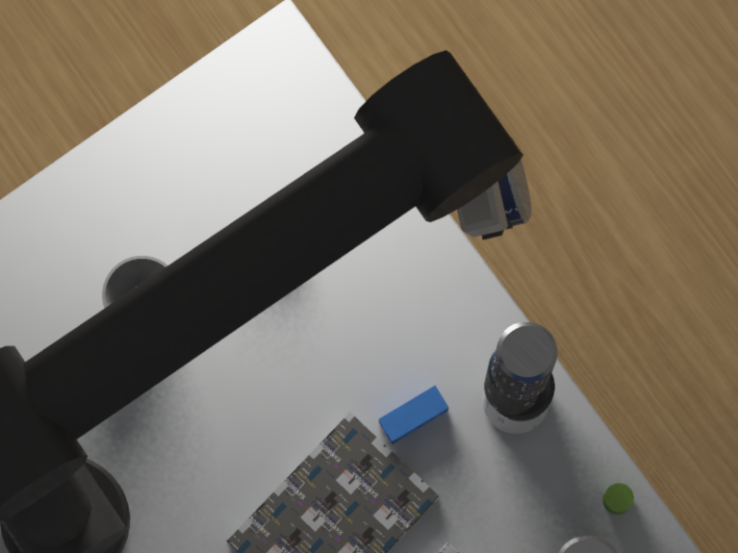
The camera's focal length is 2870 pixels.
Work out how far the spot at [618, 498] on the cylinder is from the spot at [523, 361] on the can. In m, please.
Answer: about 0.39 meters
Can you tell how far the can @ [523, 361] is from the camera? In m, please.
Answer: about 2.49 meters
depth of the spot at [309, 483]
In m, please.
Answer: about 2.84 meters
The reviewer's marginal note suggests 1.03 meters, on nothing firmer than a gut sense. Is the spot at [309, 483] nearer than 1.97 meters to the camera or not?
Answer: no
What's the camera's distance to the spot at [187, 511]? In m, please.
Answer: about 2.86 meters
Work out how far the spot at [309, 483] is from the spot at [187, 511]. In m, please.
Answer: about 0.13 meters
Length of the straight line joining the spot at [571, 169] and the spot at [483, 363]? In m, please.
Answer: about 0.87 meters
